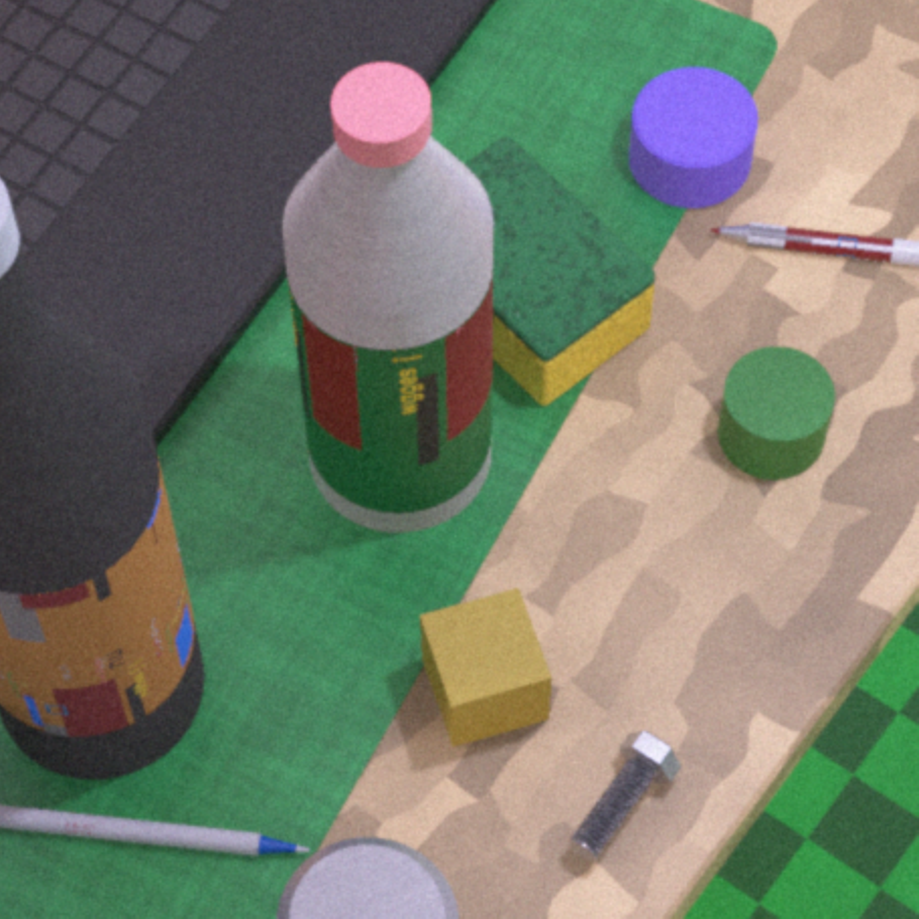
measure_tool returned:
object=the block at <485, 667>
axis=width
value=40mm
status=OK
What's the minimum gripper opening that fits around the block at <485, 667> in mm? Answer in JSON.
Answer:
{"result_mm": 40}
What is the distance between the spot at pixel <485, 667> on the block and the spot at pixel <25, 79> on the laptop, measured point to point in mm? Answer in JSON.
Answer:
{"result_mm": 330}
